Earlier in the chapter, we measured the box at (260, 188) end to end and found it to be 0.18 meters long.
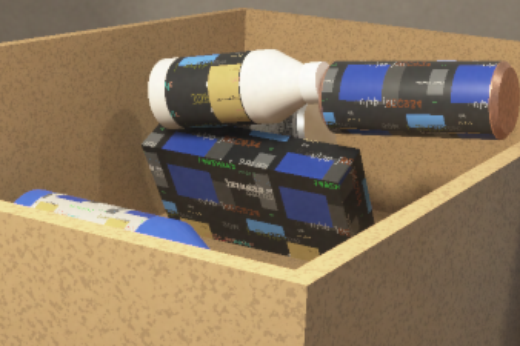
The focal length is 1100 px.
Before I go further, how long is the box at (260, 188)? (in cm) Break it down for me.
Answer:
Actual span ≈ 18.0 cm (your figure)
Answer: 18.0 cm
